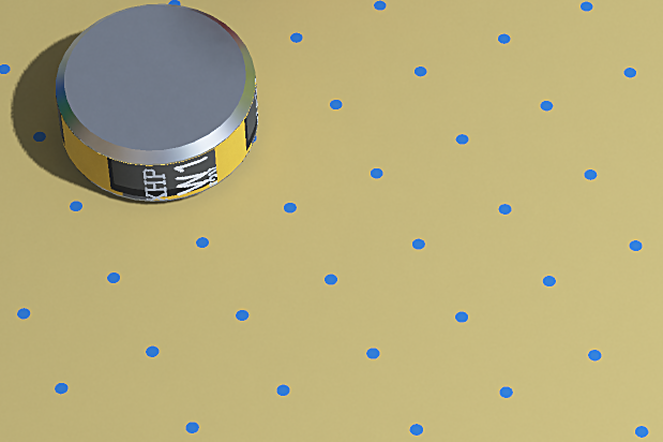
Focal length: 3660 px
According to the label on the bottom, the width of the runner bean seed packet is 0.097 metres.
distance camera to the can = 1.54 metres
